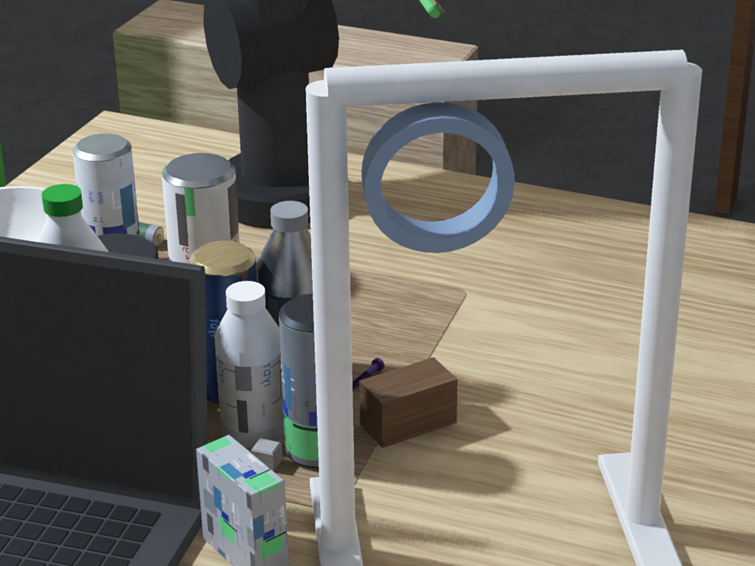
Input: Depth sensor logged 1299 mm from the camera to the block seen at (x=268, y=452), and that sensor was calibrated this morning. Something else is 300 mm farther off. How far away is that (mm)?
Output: 1599 mm.
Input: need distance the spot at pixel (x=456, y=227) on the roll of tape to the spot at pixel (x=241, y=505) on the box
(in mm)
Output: 256 mm.
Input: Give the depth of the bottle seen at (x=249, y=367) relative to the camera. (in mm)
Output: 1295 mm.
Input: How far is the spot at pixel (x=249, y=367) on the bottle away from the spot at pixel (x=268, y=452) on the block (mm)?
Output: 68 mm.
